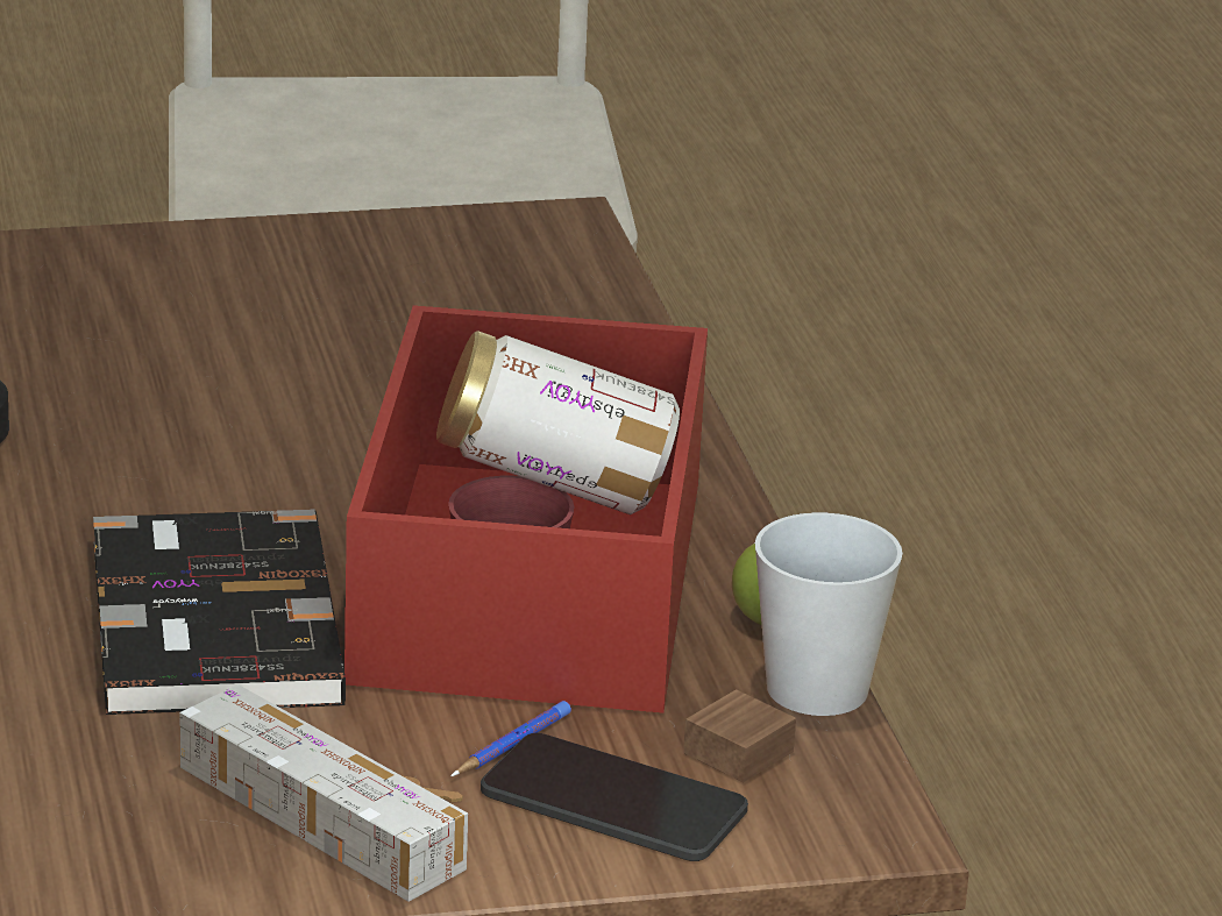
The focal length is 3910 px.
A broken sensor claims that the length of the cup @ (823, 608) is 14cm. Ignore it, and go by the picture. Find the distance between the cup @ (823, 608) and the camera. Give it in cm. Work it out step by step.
Real span ~ 12.6 cm
Opposite edges: (828, 513), (828, 715)
Span in the image = 715 - 513 = 202 px
Depth = focal length * real span / span in the image = 3910 * 12.6 / 202 = 243.9 cm
